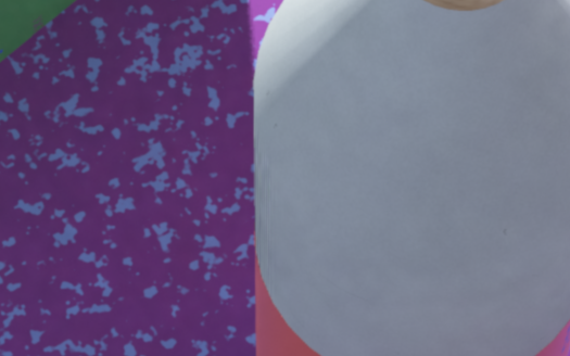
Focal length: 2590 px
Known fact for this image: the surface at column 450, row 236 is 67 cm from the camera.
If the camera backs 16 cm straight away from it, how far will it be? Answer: 83 cm
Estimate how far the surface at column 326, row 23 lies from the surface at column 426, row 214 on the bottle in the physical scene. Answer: about 5.5 cm
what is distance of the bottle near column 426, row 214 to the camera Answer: about 66.6 cm
